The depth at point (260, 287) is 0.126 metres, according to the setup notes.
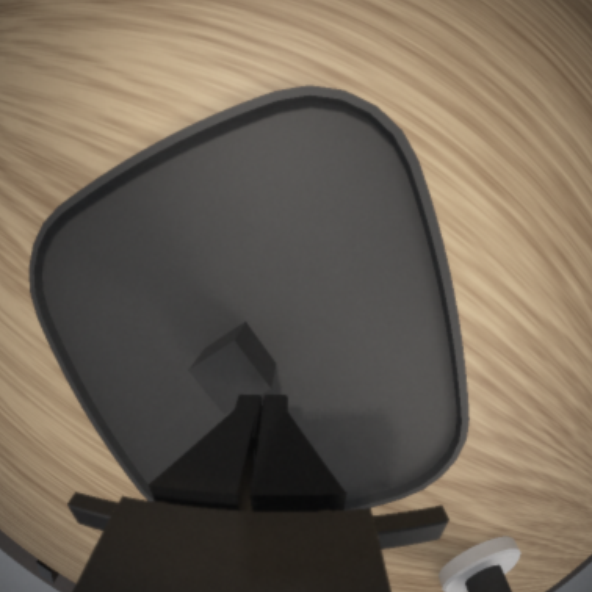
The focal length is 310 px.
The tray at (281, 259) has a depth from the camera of 0.123 metres.
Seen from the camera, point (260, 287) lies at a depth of 0.126 metres.
